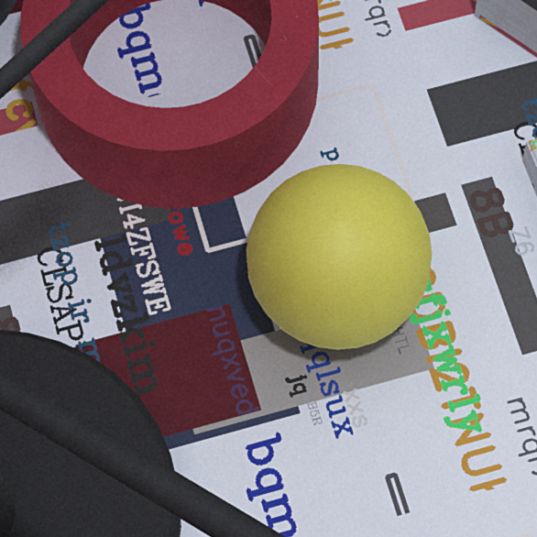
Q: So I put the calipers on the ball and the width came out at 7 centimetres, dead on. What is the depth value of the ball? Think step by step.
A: True span ≈ 7.0 cm (your figure)
Opposite edges: (246, 256), (431, 256)
Span in the image = 431 - 246 = 185 px
Focal length ≈ 1970 px
Distance = focal length × true span / span in the image = 1970 × 7.0 / 185 = 74.5 cm
